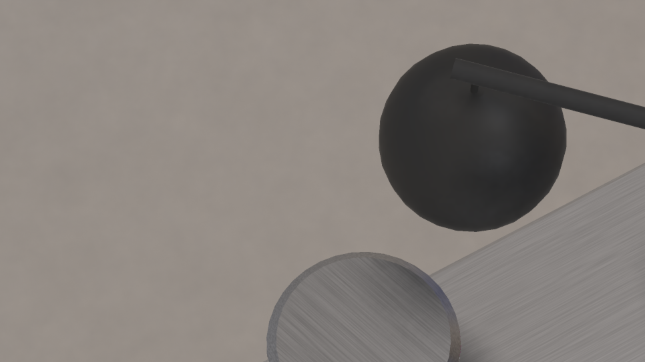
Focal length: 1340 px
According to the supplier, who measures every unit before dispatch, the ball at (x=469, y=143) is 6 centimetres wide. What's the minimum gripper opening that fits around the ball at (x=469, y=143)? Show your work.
Actual size = 6.0 cm, as given
No estimate is needed, so the answer is 6.0 cm.
